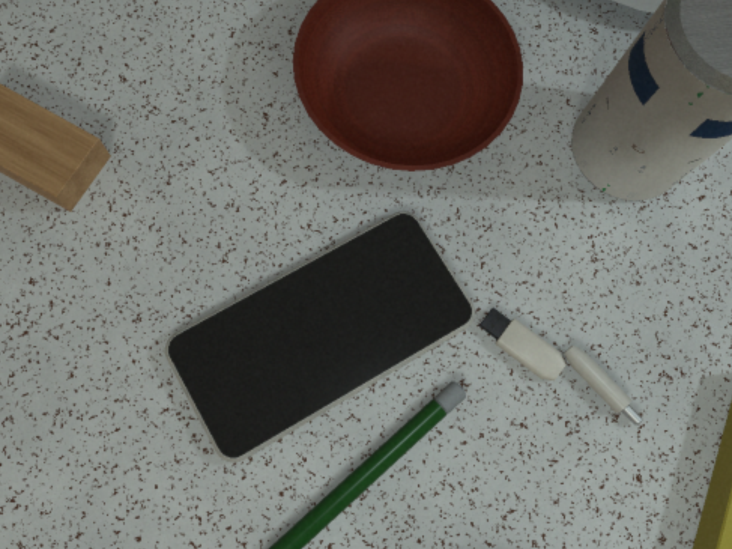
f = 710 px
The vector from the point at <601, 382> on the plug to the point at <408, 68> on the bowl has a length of 20.5 centimetres.
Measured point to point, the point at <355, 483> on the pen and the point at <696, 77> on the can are 23.4 centimetres apart.
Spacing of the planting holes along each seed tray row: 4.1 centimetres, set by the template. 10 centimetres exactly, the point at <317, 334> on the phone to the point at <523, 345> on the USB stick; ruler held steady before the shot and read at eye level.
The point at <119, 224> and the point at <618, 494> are 27.6 centimetres apart.
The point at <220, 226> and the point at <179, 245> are 2.2 centimetres apart.
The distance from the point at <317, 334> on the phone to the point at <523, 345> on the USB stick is 10 centimetres.
